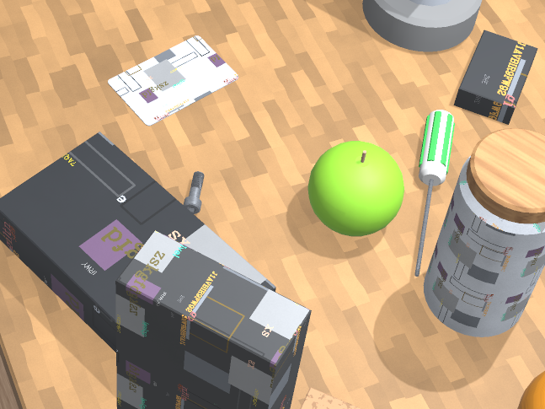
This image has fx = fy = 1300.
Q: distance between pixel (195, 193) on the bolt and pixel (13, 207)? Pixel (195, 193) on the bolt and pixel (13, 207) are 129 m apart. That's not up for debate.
129 m can't be right. It looks like about 129 mm.
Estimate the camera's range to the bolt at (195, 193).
905 mm.
